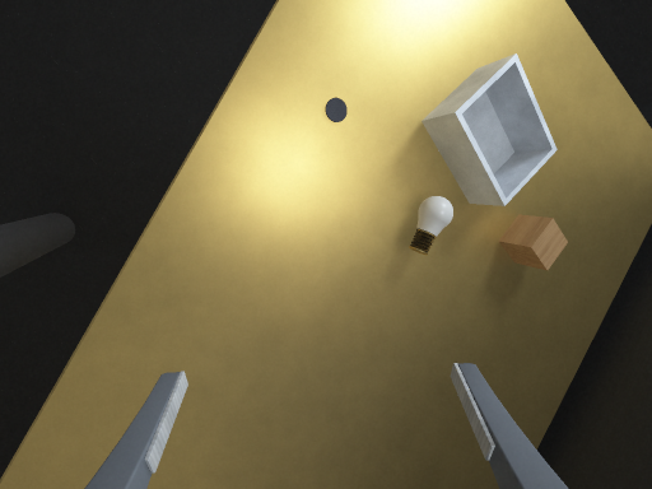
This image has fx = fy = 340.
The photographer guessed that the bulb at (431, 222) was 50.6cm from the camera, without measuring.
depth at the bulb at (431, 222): 41.6cm.
